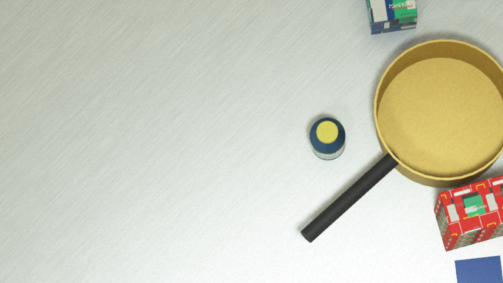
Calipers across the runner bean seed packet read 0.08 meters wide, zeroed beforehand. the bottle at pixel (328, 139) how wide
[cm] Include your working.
Distance from the camera ≈ 305.8 cm
Opposite edges: (309, 138), (345, 138)
Apparent size = 345 - 309 = 36 px
Focal length ≈ 2170 px
Physical size = distance from the camera * apparent size / focal length = 305.8 * 36 / 2170 = 5.1 cm
